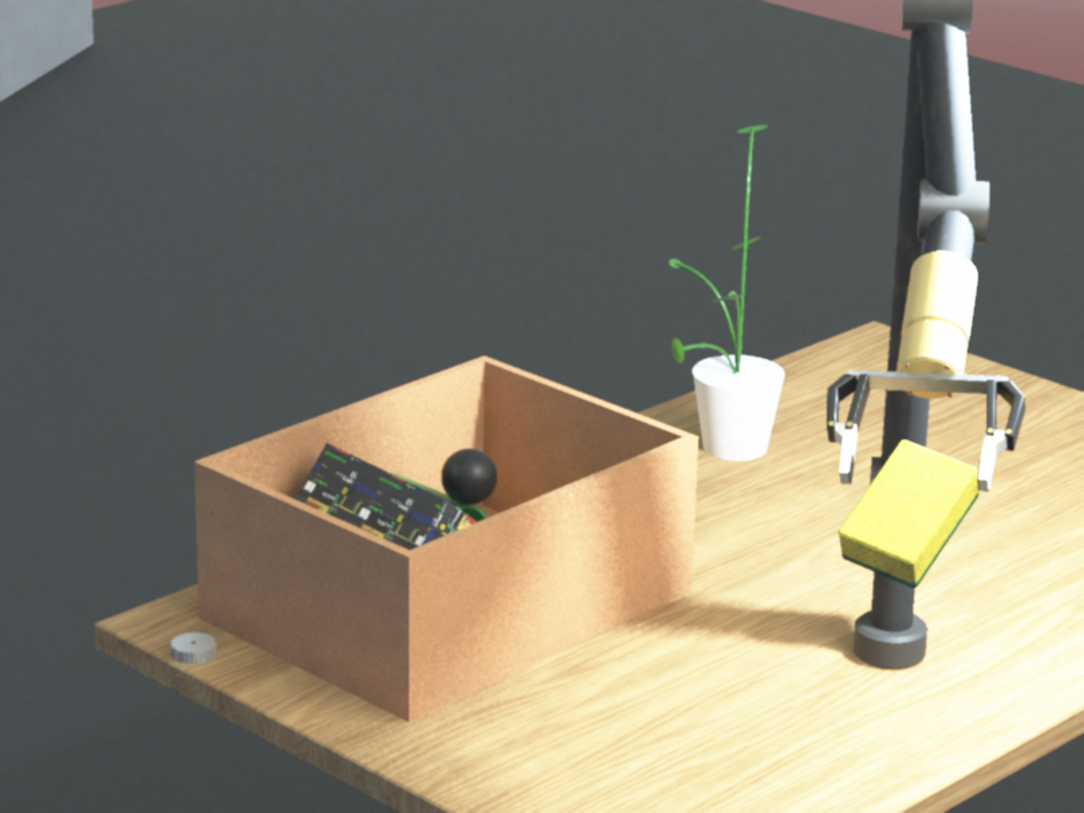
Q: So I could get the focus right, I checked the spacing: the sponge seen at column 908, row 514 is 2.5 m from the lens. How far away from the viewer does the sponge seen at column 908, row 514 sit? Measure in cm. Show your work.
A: Distance = 250.0 cm (given)
Answer: 250.0 cm
